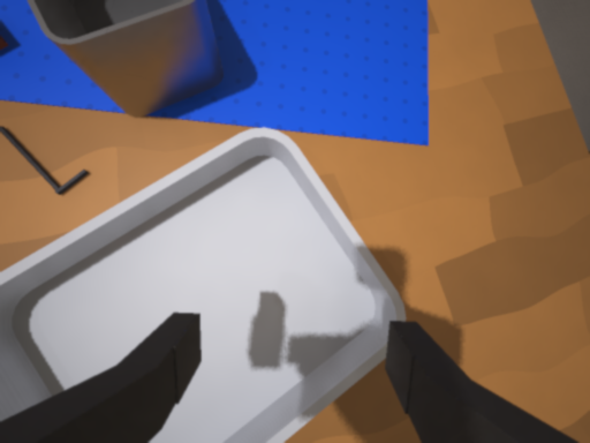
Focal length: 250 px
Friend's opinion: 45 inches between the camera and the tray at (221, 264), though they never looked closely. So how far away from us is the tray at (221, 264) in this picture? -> 7 inches
